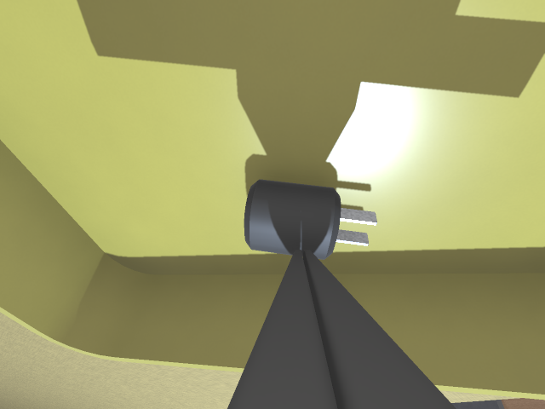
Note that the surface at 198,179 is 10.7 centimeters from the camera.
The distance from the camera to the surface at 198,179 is 10.7 centimeters.
